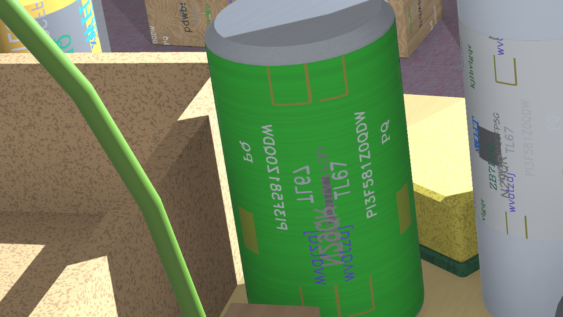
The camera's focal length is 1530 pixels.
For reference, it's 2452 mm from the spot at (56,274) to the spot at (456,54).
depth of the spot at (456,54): 3154 mm
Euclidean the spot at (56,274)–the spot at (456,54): 2452 mm
